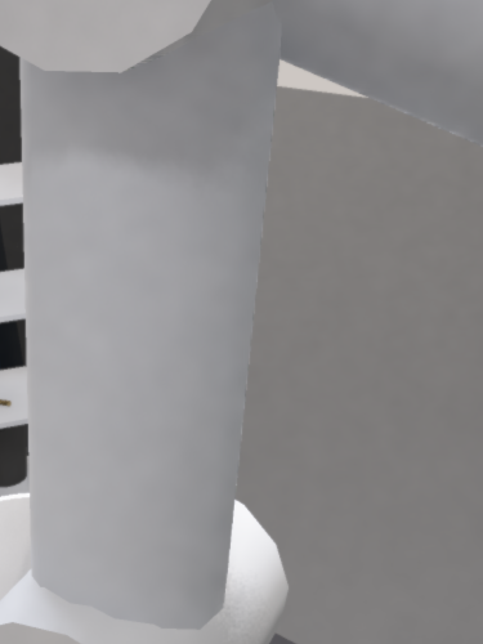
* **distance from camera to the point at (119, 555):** 29.6 cm
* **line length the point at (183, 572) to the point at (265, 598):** 6.1 cm
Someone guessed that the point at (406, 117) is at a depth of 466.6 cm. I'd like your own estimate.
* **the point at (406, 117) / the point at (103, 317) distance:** 477.5 cm
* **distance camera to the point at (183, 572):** 30.6 cm
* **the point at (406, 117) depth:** 488.3 cm
